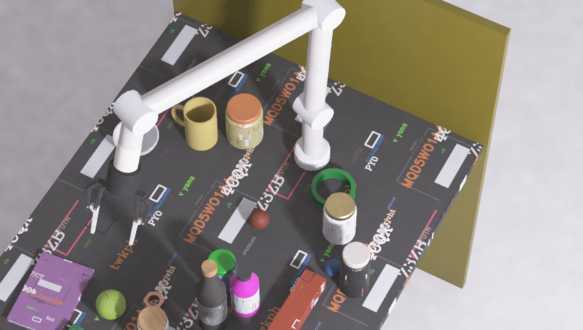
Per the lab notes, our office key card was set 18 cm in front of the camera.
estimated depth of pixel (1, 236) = 446 cm
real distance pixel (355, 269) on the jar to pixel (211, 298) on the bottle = 30 cm
